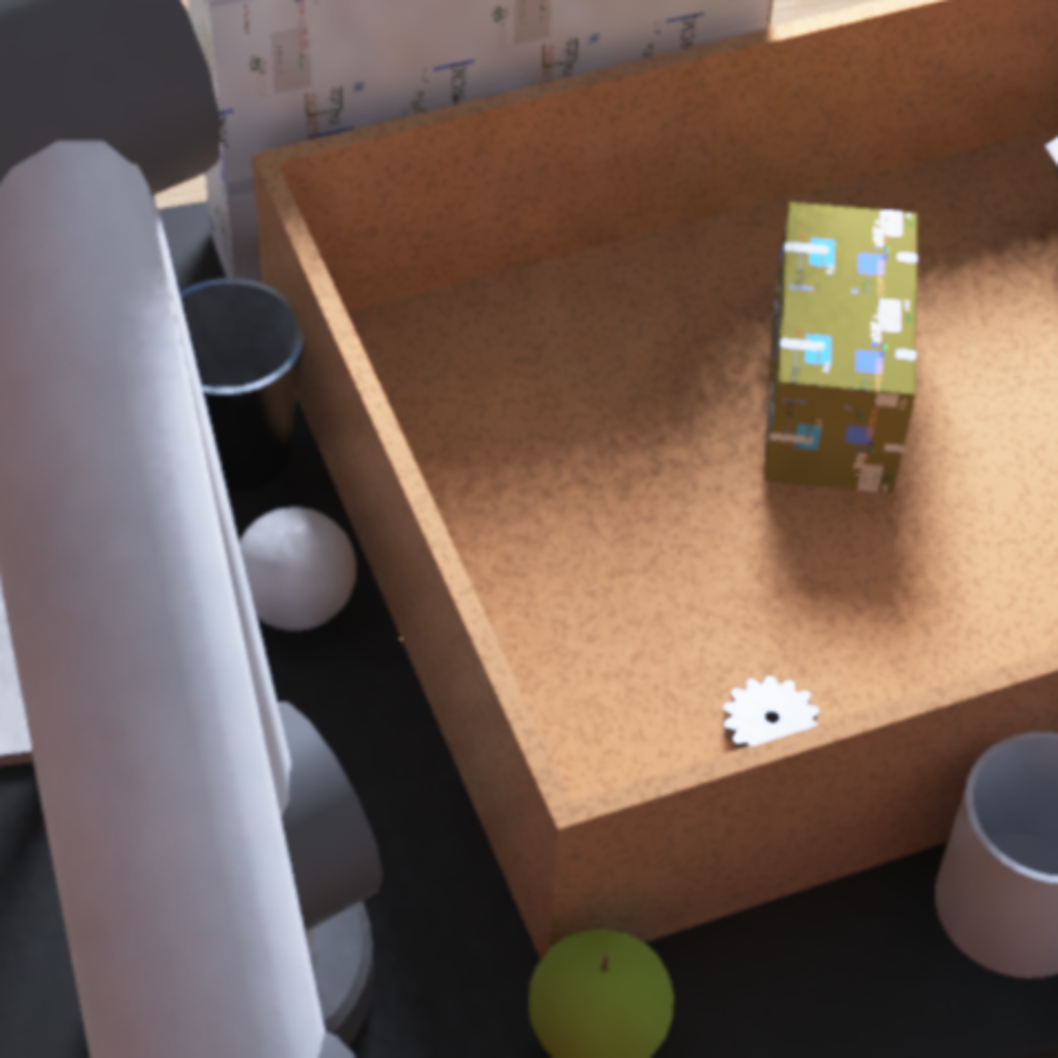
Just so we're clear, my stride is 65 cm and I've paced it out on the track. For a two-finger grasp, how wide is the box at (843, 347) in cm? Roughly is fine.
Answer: 7 cm.
